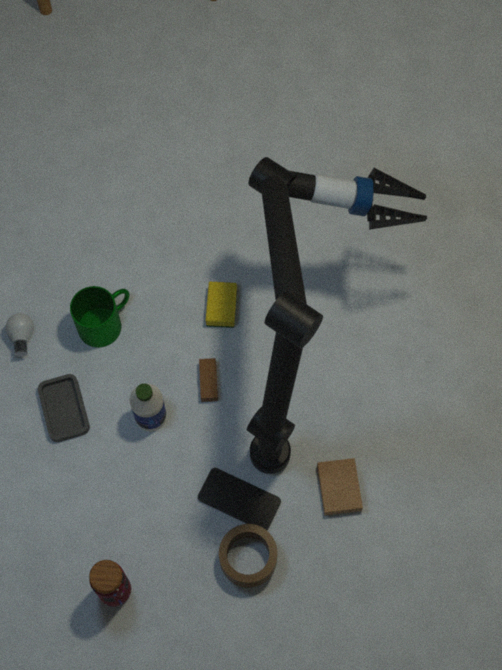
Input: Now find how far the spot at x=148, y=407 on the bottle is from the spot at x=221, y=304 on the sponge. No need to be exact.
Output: Close to 0.3 m.
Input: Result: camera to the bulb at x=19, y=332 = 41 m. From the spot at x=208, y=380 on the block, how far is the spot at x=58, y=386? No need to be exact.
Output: They're about 0.3 m apart.
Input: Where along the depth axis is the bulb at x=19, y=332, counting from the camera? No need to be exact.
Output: That 41 m doesn't fit this picture. I'd estimate 2.1 m.
